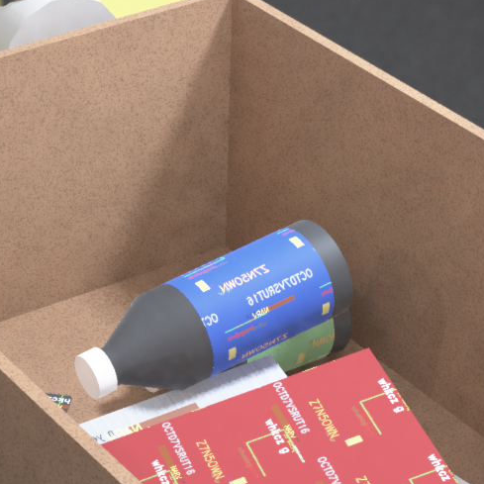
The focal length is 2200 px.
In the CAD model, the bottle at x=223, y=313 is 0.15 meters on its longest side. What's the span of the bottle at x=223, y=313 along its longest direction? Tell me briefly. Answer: I'll go with the given 0.15 meters.
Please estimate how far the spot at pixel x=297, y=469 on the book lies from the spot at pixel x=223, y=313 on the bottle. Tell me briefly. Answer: It comes to 0.11 meters.
